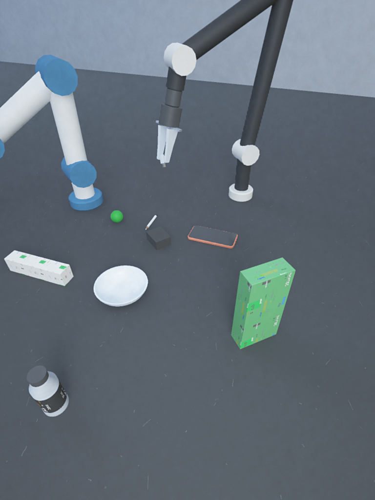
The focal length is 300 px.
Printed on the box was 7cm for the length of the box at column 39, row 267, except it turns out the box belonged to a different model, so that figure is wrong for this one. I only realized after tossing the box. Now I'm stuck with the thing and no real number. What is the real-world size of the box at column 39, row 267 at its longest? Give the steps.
Distance: about 79.9 cm
Endpoints: (5, 257), (72, 277)
Span in pixels = sqrt((72 - 5)^2 + (277 - 257)^2) = 70 px
Real span = distance * span in pixels / focal length = 79.9 * 70 / 300 = 18.6 cm
